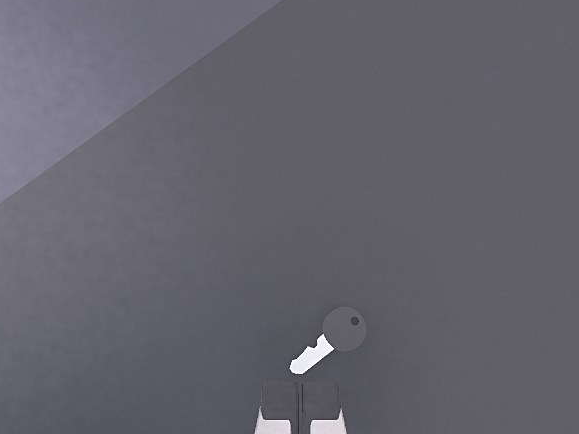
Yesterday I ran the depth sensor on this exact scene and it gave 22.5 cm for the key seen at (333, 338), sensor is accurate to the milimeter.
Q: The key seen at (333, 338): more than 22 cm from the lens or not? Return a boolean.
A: True
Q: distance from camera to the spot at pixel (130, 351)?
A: Roughly 23.6 cm
